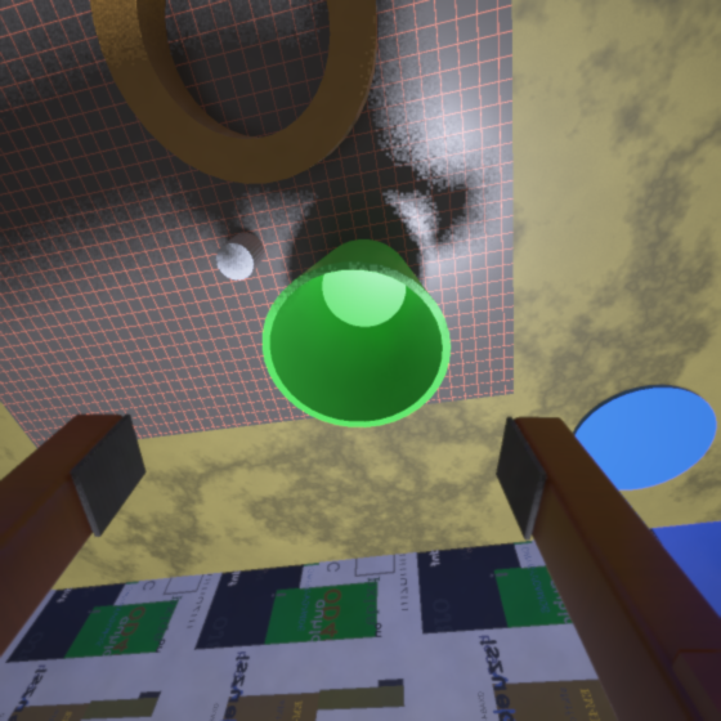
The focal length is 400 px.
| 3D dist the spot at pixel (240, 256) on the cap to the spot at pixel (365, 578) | 0.577 m |
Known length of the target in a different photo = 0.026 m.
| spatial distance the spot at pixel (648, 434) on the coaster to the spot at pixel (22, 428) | 0.452 m |
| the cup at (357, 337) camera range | 0.234 m |
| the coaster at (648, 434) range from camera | 0.274 m |
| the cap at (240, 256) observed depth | 0.206 m |
